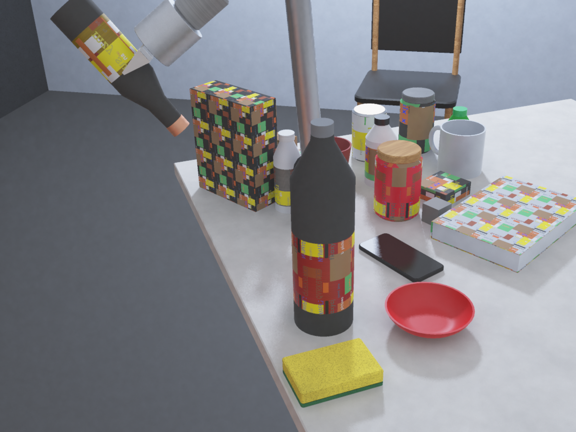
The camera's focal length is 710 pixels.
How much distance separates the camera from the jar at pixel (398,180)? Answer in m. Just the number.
1.259
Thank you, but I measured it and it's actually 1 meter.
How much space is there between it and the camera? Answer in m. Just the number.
1
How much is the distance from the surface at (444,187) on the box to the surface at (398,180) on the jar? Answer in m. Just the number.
0.116
